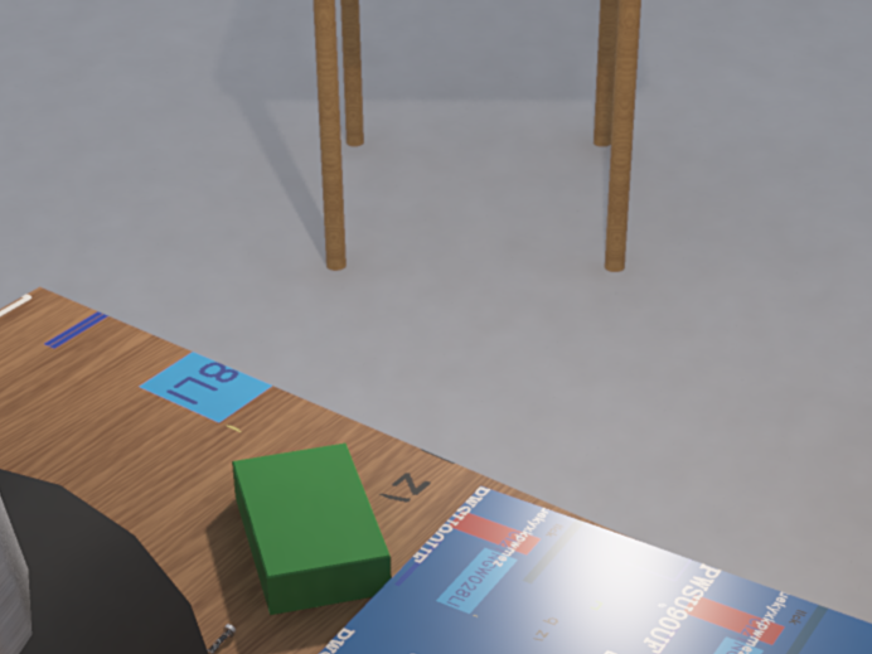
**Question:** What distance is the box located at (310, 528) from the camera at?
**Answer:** 0.799 m.

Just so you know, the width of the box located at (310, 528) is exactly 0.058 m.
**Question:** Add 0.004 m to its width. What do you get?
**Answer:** 0.062 m.

